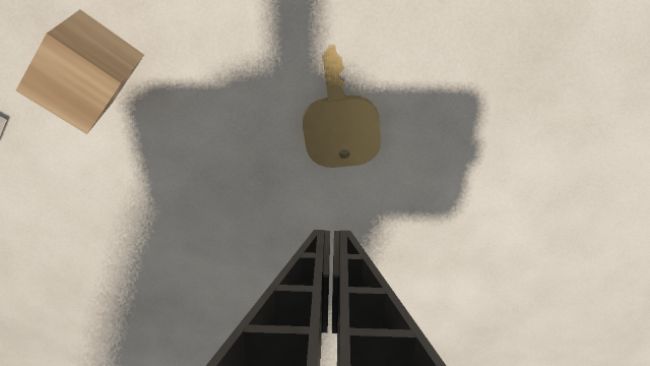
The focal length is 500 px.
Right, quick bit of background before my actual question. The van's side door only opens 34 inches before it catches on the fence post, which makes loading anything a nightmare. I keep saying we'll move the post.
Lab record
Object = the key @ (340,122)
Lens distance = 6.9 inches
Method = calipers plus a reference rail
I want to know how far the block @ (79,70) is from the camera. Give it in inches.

5.7

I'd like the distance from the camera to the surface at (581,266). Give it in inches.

8.6

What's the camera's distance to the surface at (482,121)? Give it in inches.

7

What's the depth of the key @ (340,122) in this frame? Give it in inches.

6.9

